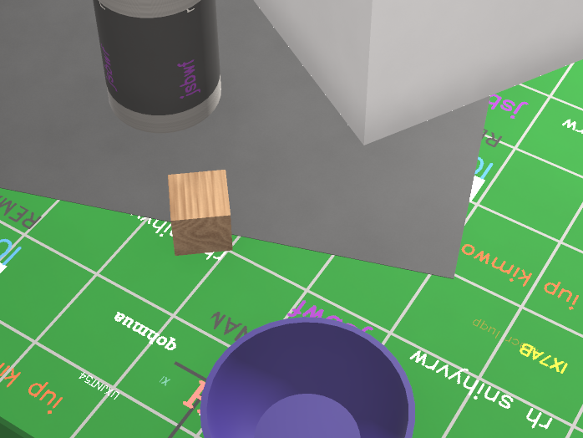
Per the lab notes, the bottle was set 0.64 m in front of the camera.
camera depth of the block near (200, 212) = 0.629 m
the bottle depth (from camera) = 0.64 m
